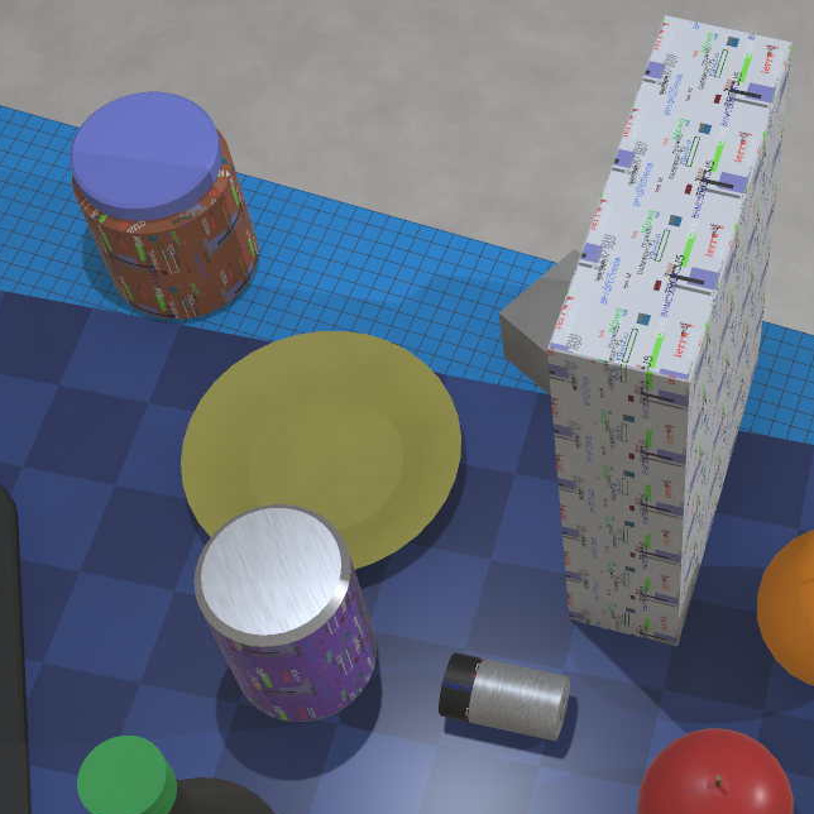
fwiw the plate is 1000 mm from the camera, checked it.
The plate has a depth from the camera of 1000 mm.
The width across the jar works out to 79 mm.
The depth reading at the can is 839 mm.
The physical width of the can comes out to 68 mm.
